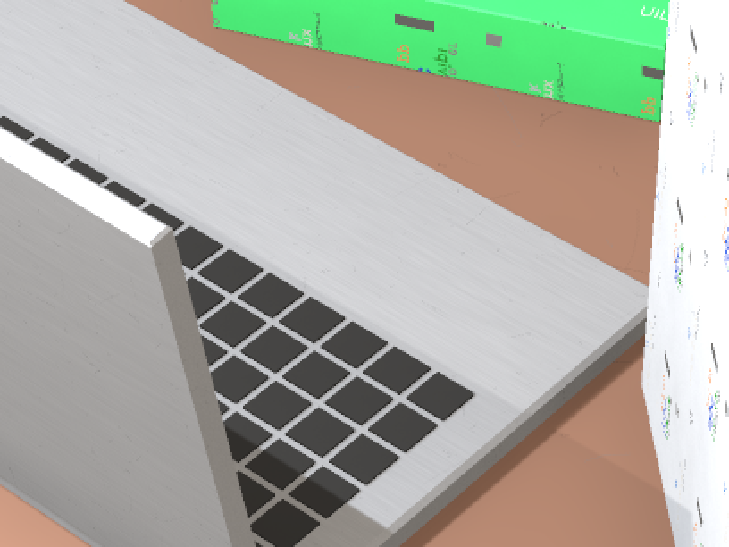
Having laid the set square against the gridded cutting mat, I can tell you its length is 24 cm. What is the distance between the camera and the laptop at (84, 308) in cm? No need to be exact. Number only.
75

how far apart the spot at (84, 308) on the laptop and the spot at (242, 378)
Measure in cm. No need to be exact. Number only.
17

